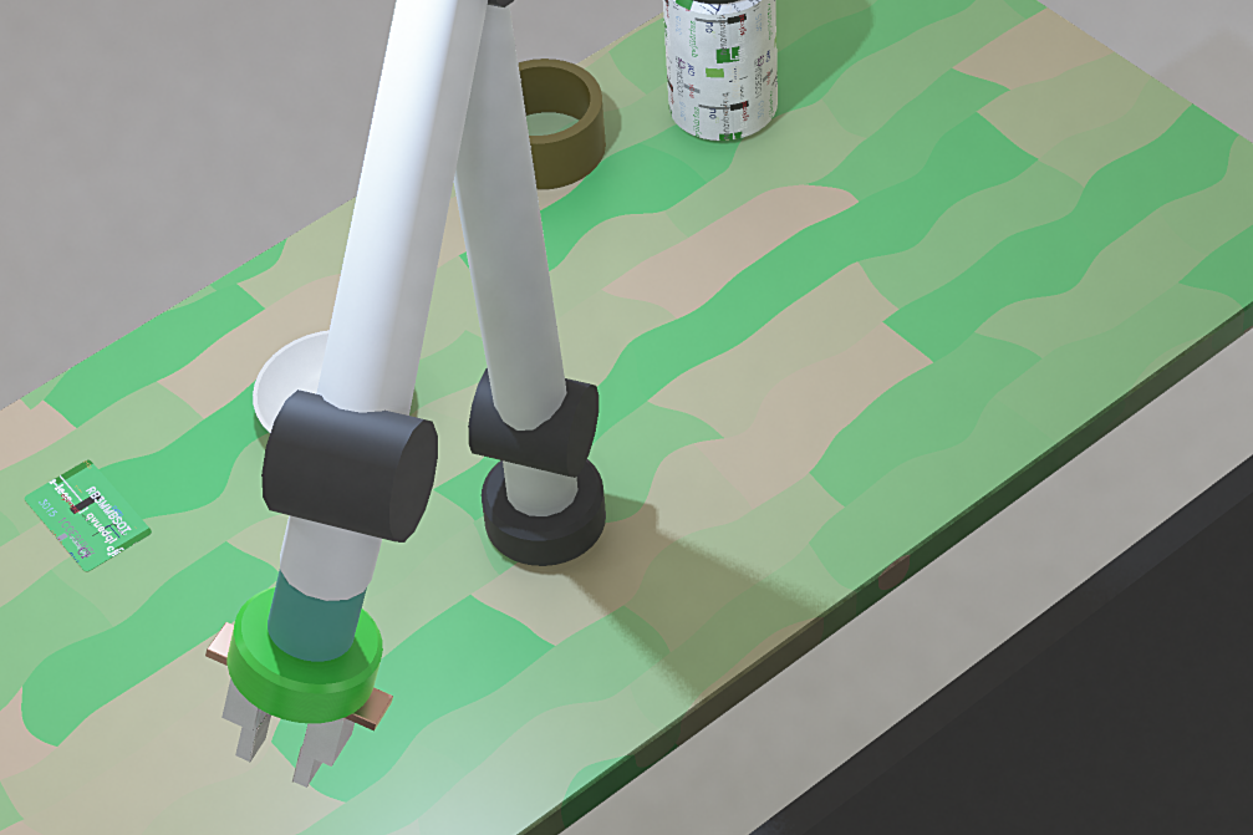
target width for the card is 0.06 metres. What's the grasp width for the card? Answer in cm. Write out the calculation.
Distance: about 200.3 cm
Endpoints: (59, 539), (116, 491)
Apparent size = sqrt((116 - 59)^2 + (539 - 491)^2) = 75 px
Focal length: about 2910 px
True size = distance * apparent size / focal length = 200.3 * 75 / 2910 = 5.2 cm
